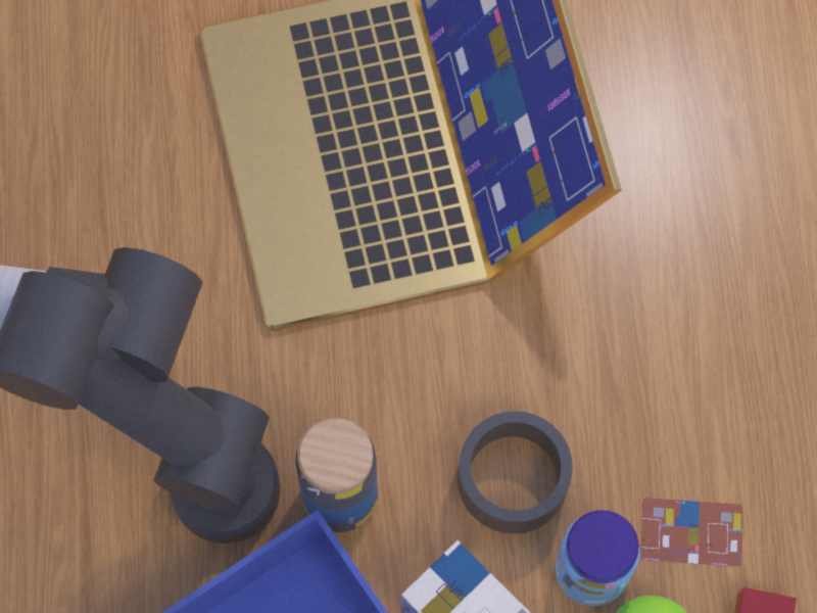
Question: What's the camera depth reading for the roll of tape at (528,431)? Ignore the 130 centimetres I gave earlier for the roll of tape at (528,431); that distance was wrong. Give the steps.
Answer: Actual size ≈ 9.4 cm
Edges: (458, 465), (570, 479)
Size in the image = sqrt((570 - 458)^2 + (479 - 465)^2) = 113 px
Focal length ≈ 2030 px
Depth = focal length * actual size / size in the image = 2030 * 9.4 / 113 = 168.9 cm
